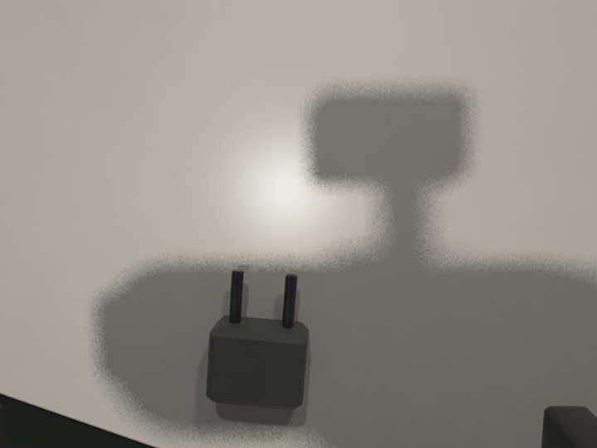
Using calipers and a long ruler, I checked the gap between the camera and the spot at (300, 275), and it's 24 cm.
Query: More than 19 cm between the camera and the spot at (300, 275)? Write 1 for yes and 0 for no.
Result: 1
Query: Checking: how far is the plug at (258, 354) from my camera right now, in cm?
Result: That's 22 cm.
